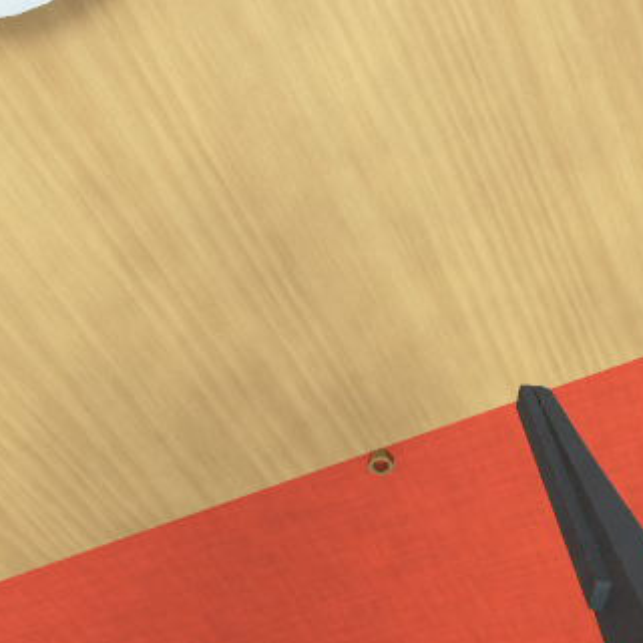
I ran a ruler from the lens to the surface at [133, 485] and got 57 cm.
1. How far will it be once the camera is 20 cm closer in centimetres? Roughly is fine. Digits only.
37
